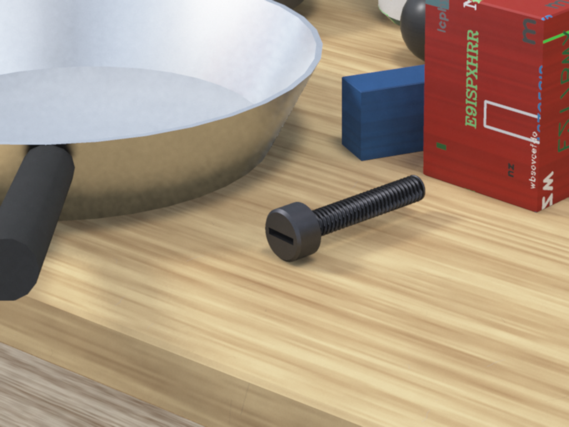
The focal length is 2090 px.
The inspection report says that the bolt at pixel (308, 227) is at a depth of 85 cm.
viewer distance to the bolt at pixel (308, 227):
85 cm
